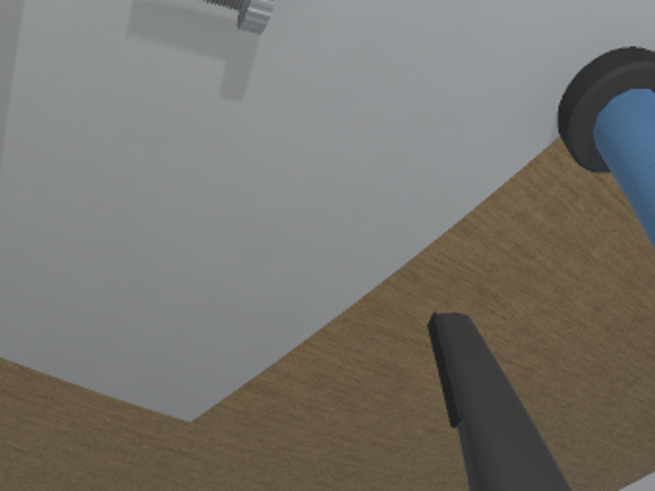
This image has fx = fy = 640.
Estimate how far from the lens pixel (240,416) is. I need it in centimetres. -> 245.7 centimetres.
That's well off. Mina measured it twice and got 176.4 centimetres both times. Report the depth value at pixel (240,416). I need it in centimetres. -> 176.4 centimetres from the camera.
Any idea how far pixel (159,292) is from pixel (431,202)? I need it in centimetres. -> 15.5 centimetres
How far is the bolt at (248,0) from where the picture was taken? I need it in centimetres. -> Depth: 20.9 centimetres.
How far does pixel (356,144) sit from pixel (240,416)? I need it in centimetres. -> It comes to 159.6 centimetres.
